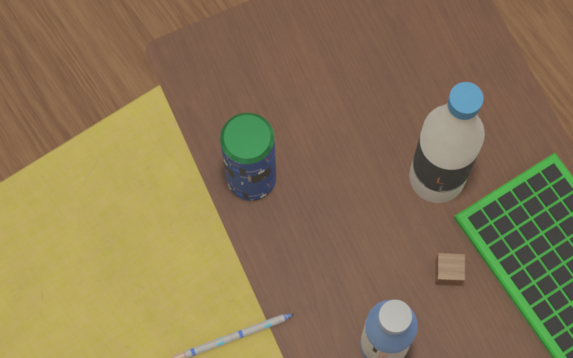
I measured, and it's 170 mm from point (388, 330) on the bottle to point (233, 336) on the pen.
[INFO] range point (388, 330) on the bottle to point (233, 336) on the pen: 170 mm
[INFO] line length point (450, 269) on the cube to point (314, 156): 159 mm
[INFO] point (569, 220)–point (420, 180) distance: 136 mm
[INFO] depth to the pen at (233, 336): 1042 mm
